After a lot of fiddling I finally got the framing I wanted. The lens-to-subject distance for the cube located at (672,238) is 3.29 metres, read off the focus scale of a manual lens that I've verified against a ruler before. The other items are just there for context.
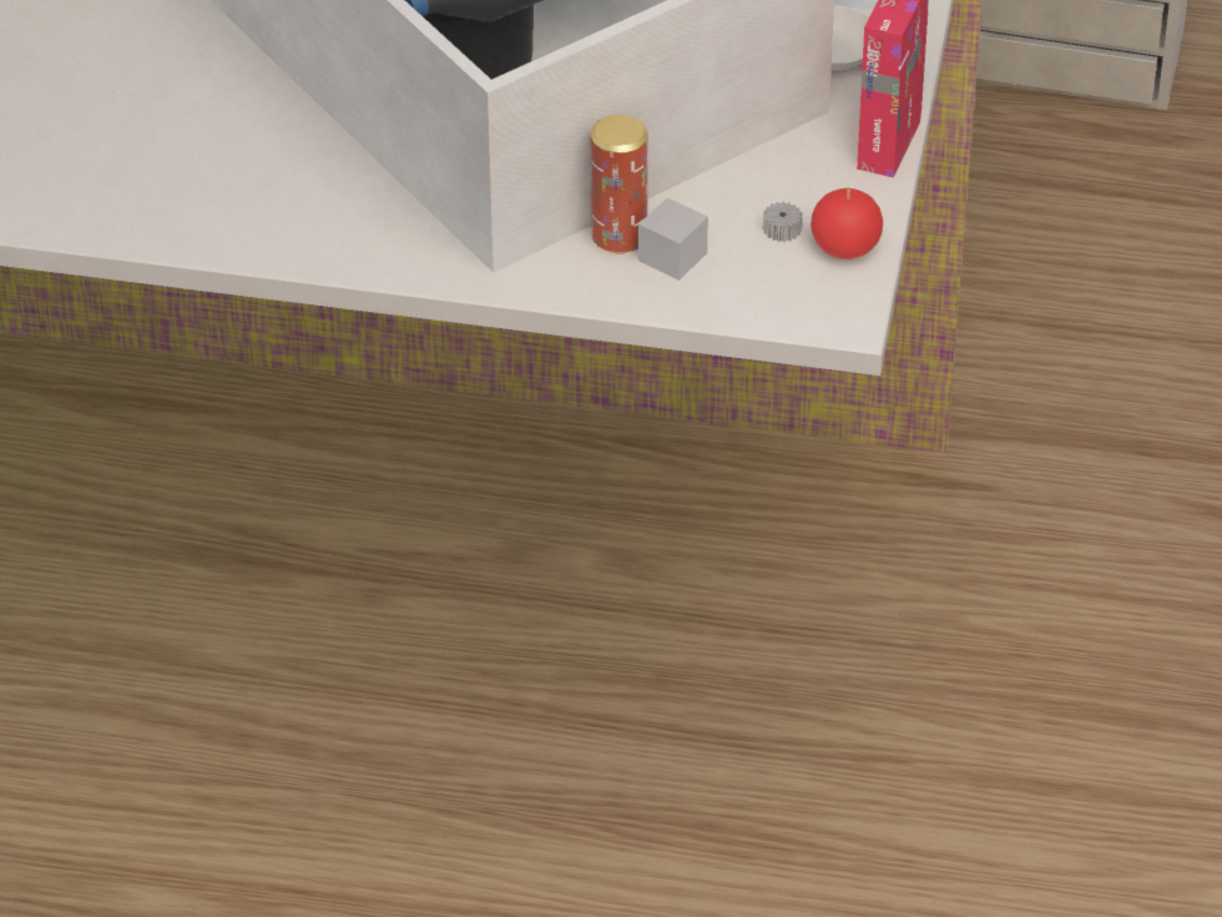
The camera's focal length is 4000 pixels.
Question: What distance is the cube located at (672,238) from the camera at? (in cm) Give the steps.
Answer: Distance from the camera ≈ 329.0 cm (given)
Answer: 329.0 cm
